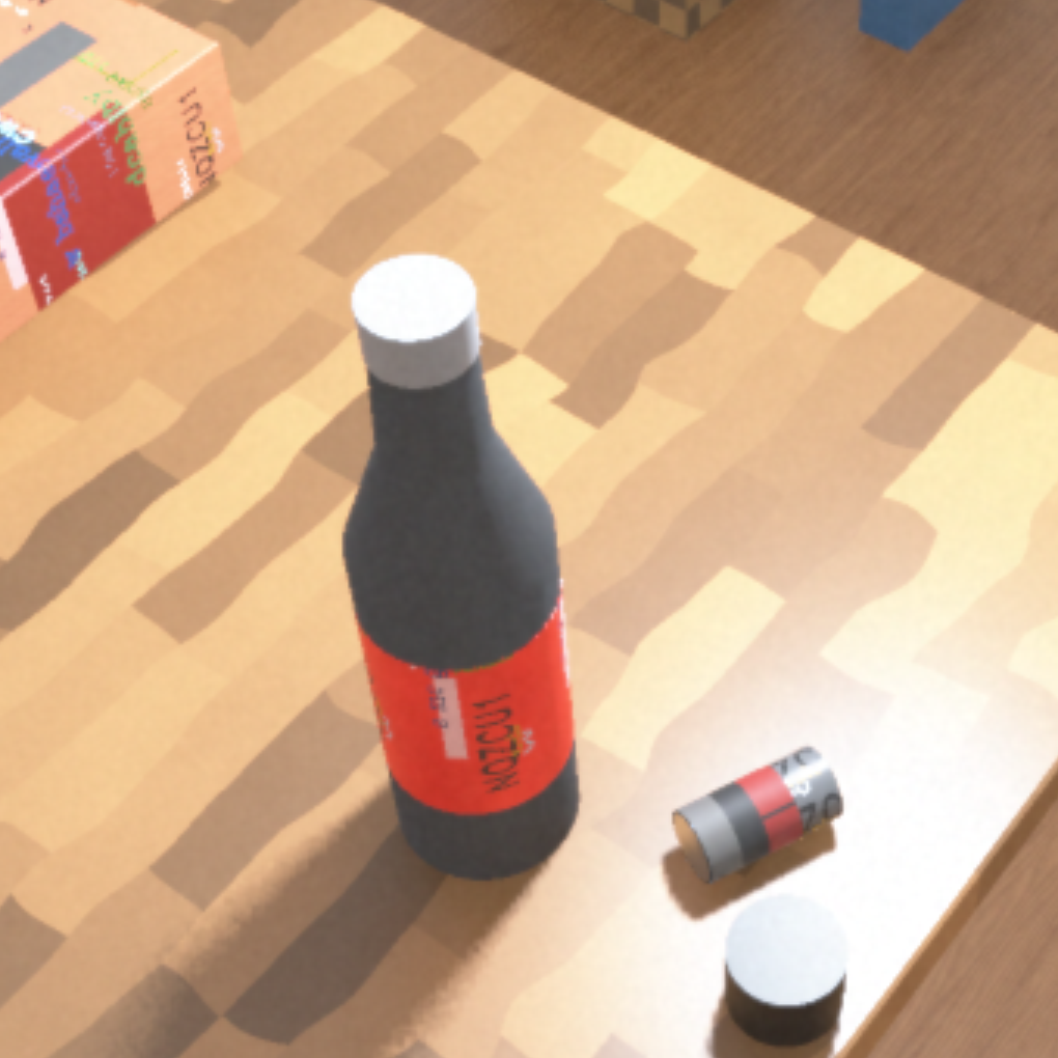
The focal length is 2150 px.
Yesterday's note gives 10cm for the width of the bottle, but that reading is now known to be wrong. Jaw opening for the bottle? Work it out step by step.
Depth ≈ 59.2 cm
Opposite edges: (351, 577), (559, 557)
Apparent size = √((559 - 351)² + (577 - 557)²) = 209 px
Actual size = depth × apparent size / focal length = 59.2 × 209 / 2150 = 5.8 cm
